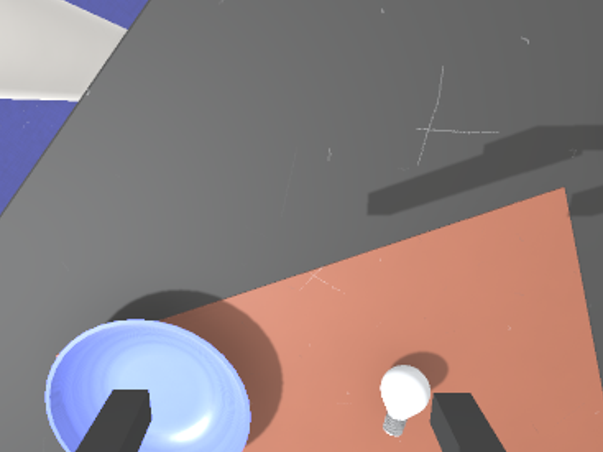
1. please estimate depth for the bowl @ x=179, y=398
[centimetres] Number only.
31.1
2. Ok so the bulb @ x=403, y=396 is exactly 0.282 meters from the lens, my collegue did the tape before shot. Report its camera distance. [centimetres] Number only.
28.2
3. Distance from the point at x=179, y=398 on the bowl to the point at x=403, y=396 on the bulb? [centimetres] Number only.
15.4
